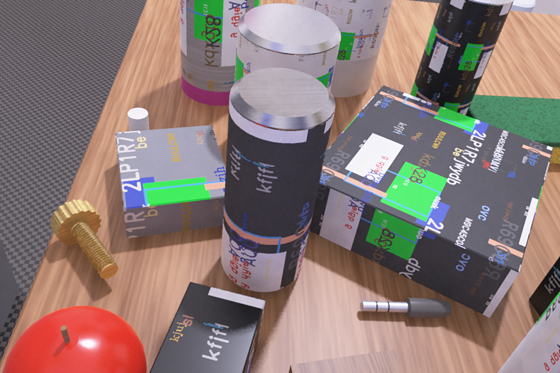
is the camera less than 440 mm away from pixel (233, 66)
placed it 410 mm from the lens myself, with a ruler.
Yes.
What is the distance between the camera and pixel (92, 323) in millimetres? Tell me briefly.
215 mm.
